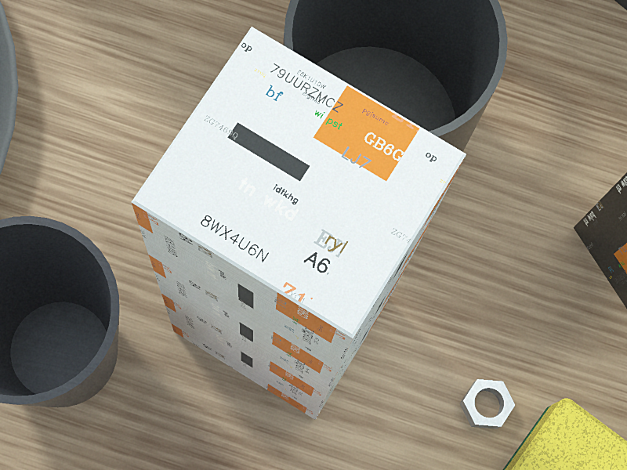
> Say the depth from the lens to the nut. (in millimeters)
It's about 543 mm away.
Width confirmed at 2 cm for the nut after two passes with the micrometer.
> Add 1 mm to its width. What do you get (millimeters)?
That comes to 21 mm.
